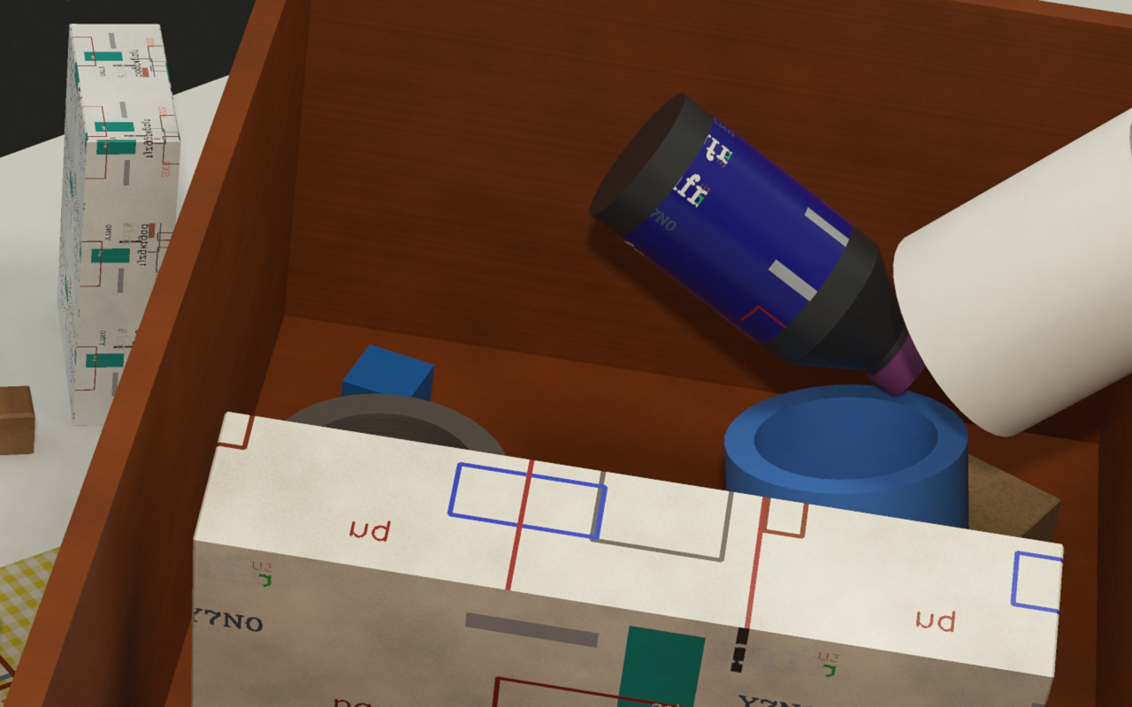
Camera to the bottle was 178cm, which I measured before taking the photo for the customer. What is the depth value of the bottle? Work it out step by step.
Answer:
Depth ≈ 178.0 cm (from the question)
Answer: 178.0 cm
